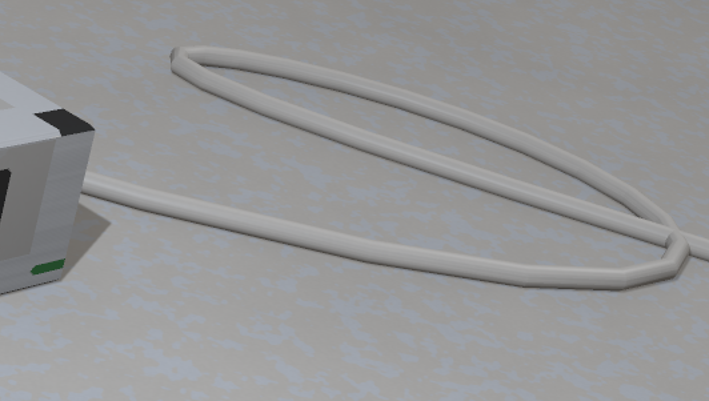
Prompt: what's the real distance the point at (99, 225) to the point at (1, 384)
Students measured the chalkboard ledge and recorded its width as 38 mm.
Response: Around 64 mm.

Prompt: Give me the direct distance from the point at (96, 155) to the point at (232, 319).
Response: Around 61 mm.

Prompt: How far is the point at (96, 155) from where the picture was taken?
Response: Around 482 mm.

